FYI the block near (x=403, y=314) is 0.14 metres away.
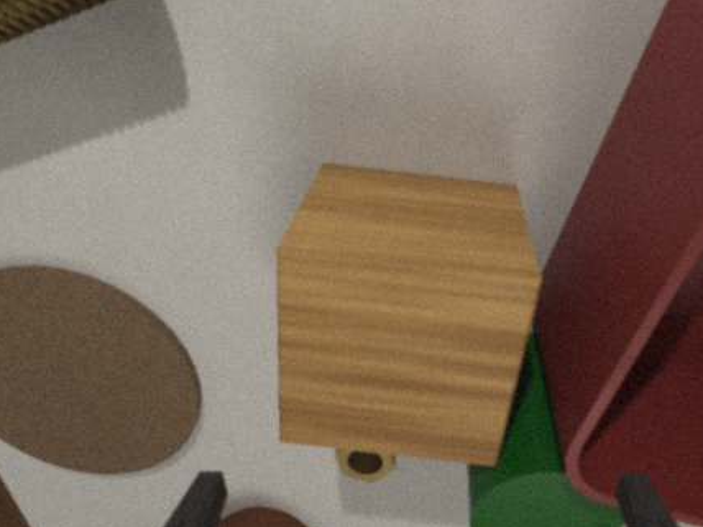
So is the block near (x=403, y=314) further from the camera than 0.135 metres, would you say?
Yes.
